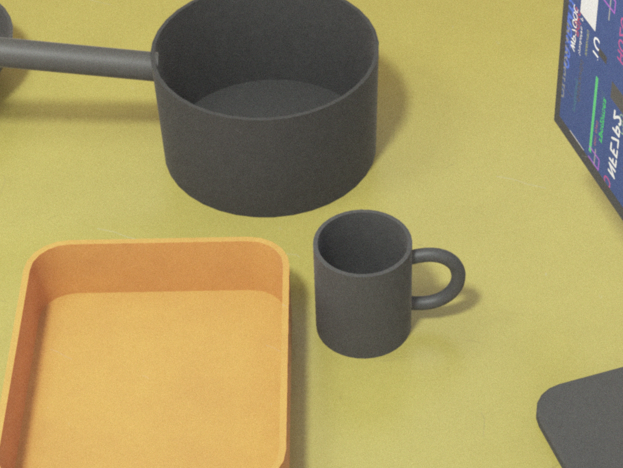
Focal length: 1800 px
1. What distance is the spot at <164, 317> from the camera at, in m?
1.259
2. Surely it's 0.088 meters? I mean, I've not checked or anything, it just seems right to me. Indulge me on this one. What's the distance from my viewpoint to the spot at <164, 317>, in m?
1.259
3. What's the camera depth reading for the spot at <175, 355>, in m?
1.232
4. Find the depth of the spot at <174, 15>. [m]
1.367
